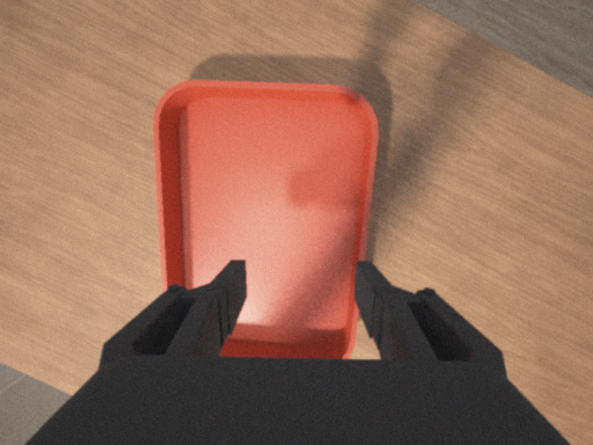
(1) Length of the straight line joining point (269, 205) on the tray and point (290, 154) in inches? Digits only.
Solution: 2.4
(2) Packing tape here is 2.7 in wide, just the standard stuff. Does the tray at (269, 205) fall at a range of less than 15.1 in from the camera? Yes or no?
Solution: yes
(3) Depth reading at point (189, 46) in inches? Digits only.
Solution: 10.3
